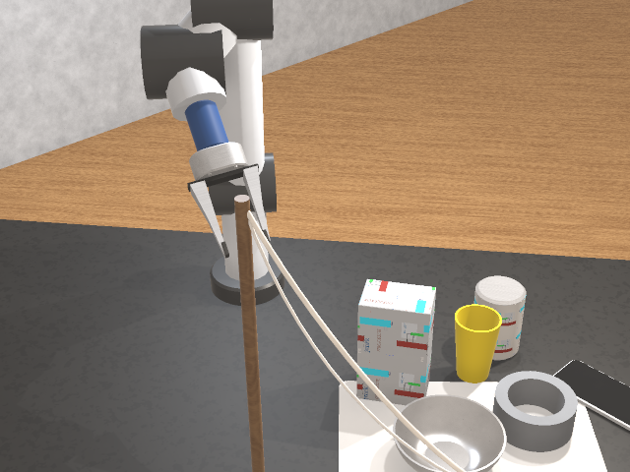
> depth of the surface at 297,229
9.8 ft
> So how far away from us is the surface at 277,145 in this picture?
11.6 ft
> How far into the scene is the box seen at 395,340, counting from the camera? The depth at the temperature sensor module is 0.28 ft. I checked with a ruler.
4 ft
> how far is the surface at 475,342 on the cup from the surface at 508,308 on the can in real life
0.3 ft
